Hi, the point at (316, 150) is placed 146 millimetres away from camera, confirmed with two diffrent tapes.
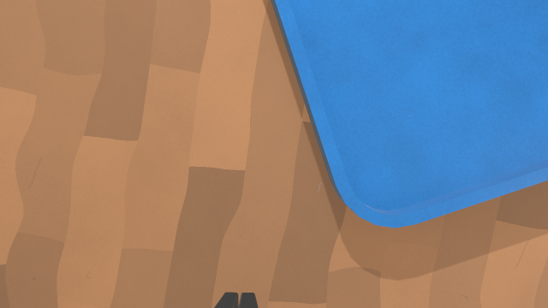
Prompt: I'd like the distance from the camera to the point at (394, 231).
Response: around 148 millimetres

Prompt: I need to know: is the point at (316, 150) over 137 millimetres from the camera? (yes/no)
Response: yes

